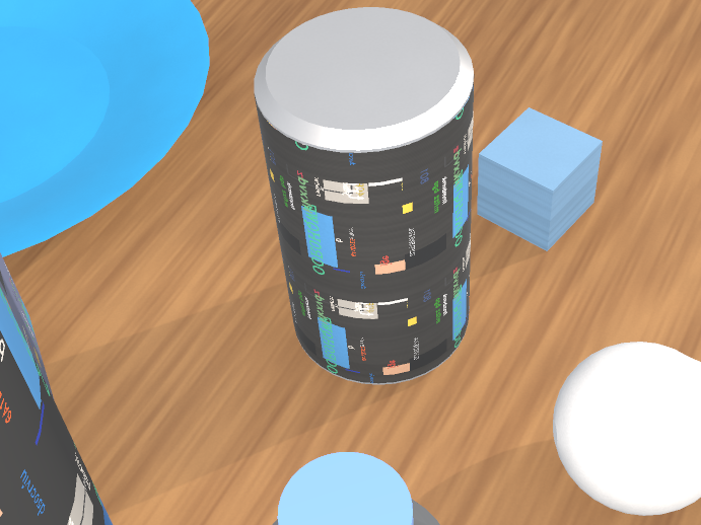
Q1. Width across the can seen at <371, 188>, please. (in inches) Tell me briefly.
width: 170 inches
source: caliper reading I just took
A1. That 170 inches doesn't fit this picture. I'd estimate 2.5 inches.

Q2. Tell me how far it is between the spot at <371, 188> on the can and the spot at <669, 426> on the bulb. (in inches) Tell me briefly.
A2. About 4.3 inches apart.

